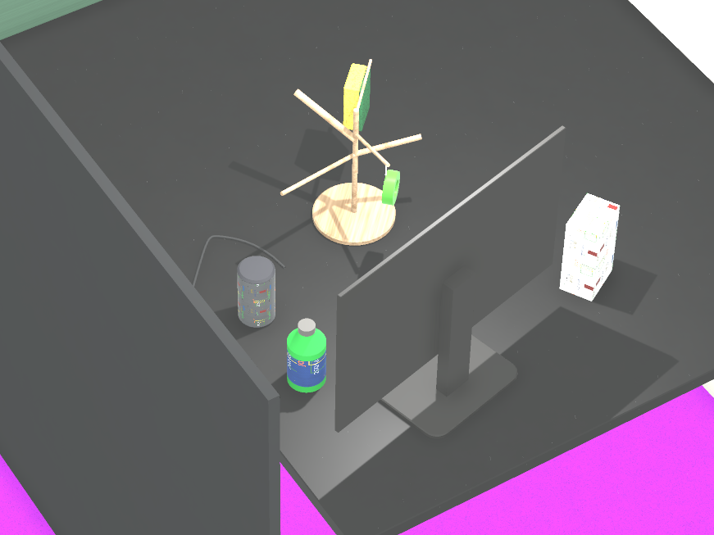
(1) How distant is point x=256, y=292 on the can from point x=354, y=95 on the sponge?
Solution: About 0.4 m.
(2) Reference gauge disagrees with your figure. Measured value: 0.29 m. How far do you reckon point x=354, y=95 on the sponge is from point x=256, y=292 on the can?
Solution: 0.29 m
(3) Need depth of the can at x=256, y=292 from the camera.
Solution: 3.47 m.
